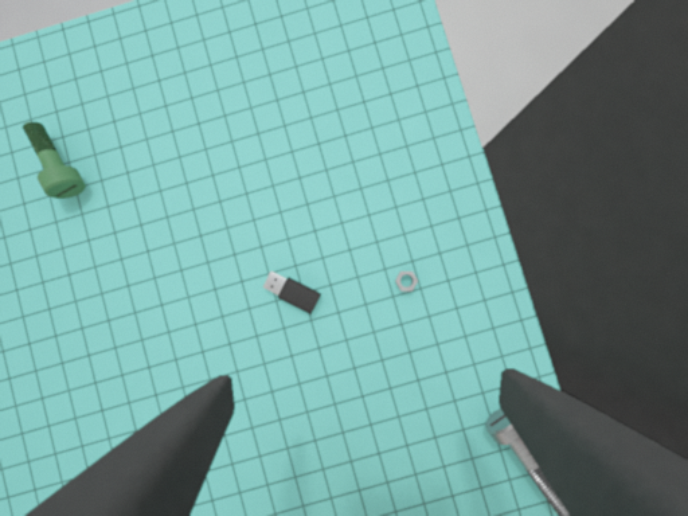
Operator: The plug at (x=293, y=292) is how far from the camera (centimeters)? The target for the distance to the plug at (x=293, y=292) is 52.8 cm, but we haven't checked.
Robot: approx. 21.5 cm
